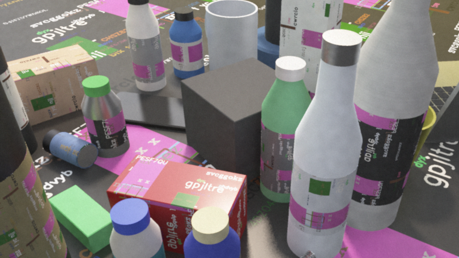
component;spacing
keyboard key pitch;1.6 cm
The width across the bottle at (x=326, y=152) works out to 5.8 cm.
